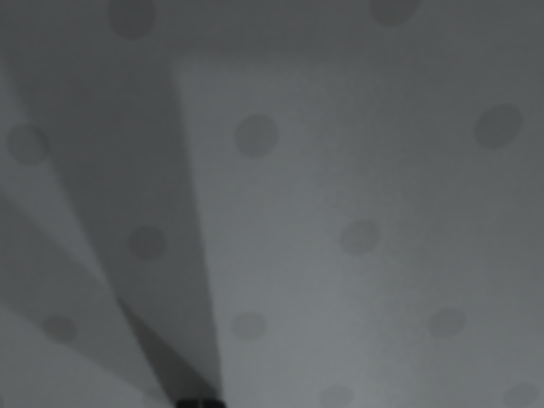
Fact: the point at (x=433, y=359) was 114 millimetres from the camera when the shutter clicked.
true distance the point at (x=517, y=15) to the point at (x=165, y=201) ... 62 millimetres
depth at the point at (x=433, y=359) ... 114 millimetres
